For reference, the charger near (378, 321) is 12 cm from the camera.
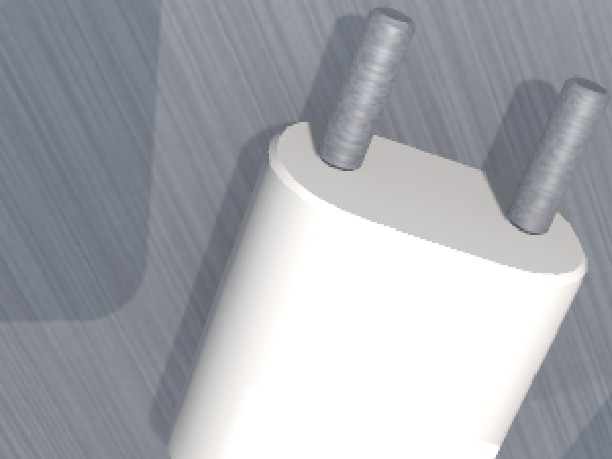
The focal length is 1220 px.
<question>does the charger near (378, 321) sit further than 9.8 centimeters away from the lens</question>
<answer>yes</answer>
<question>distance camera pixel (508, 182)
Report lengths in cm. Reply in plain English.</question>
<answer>It's 13.8 centimeters away.</answer>
